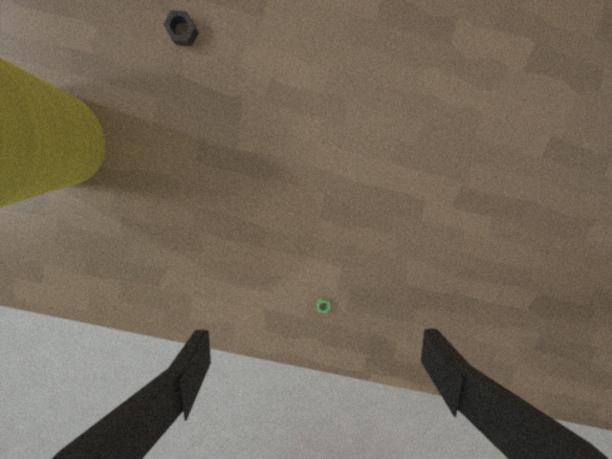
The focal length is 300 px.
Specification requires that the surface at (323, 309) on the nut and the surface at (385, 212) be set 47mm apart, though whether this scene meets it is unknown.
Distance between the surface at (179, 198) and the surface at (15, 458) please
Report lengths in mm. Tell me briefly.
Straight-line distance, the surface at (179, 198) to the surface at (15, 458): 1637mm.

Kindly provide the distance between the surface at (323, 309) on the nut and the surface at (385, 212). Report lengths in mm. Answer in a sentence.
In the real scene, the surface at (323, 309) on the nut and the surface at (385, 212) are separated by 86mm, point to point.

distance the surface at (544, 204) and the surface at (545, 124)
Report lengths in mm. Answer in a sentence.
The distance from the surface at (544, 204) to the surface at (545, 124) is 56mm.

